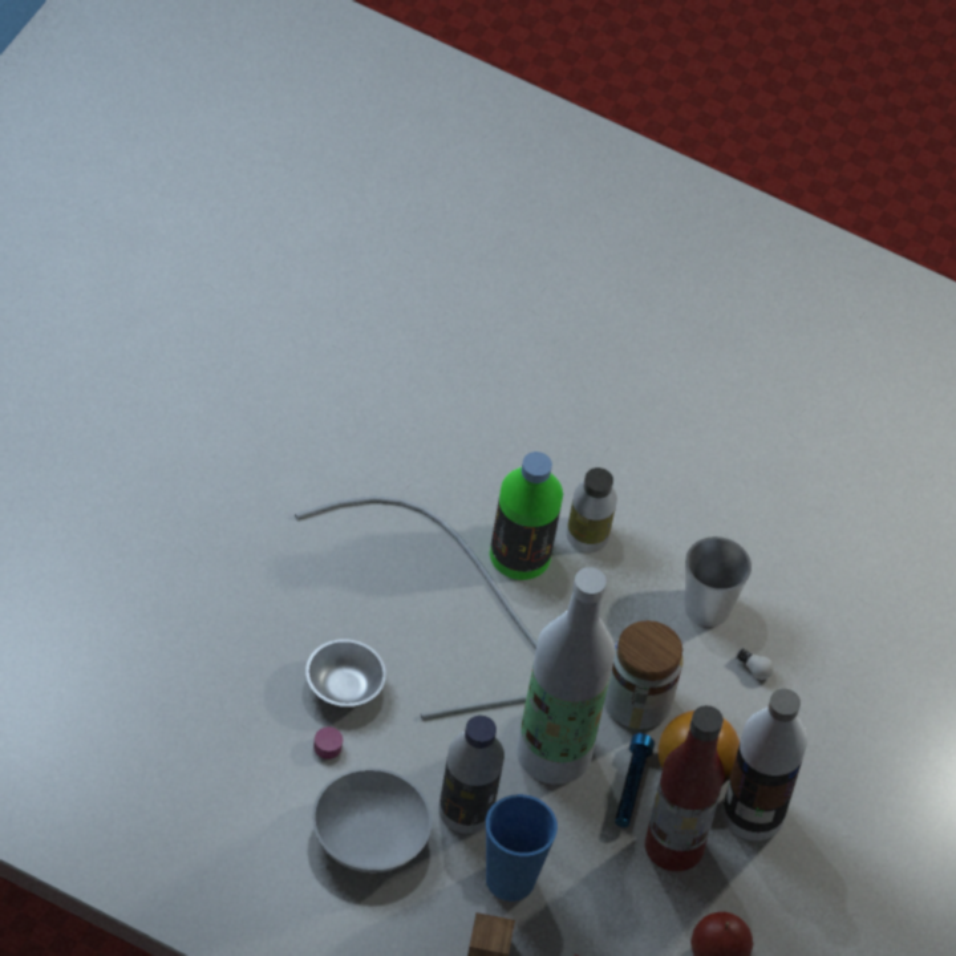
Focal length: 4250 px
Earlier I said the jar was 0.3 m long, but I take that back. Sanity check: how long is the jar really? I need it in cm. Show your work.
Depth ~ 425.4 cm
Endpoints: (635, 726), (654, 622)
Size in the image = sqrt((654 - 635)**2 + (726 - 622)**2) = 106 px
Actual size = depth * size in the image / focal length = 425.4 * 106 / 4250 = 10.6 cm
